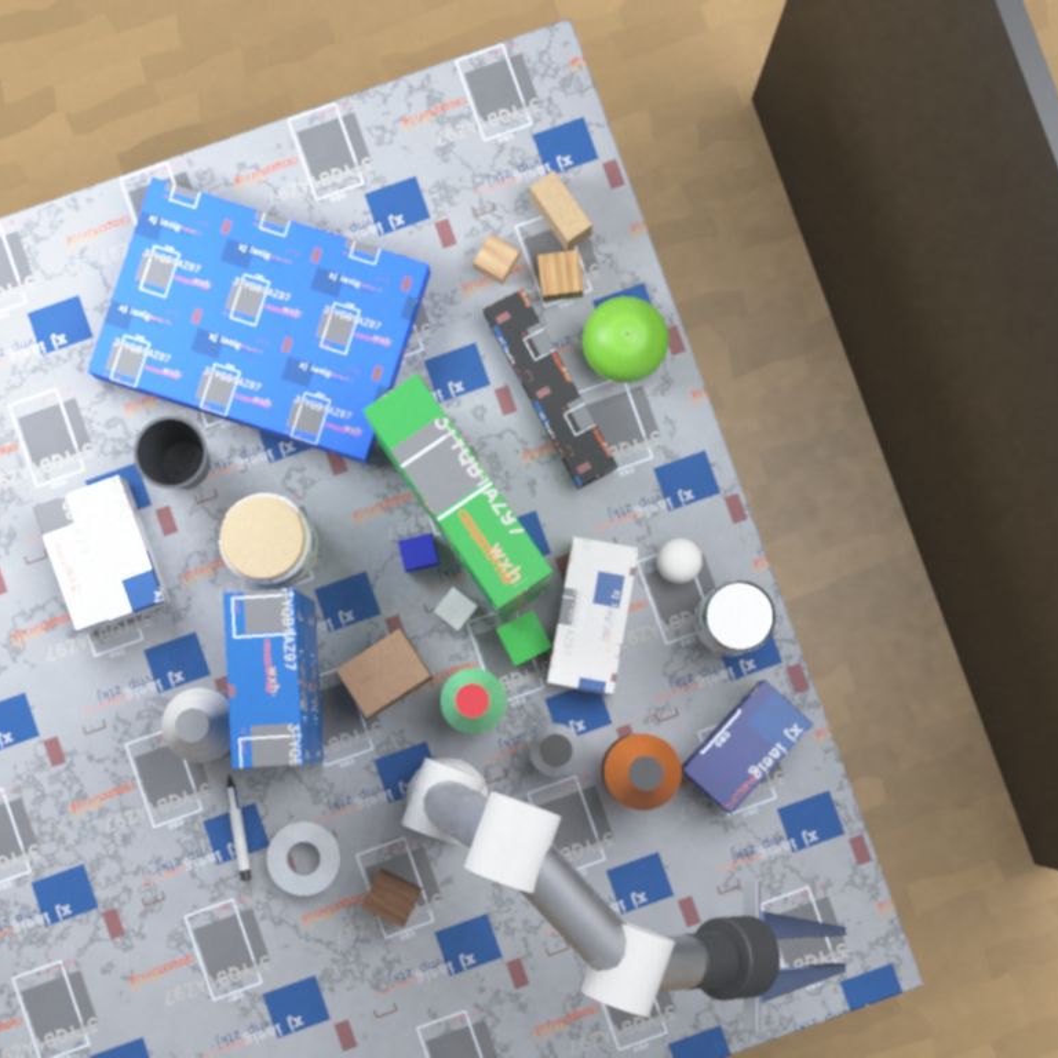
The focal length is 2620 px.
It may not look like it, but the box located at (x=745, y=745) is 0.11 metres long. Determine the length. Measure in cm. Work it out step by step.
True size ≈ 11.0 cm (given)
Answer: 11.0 cm
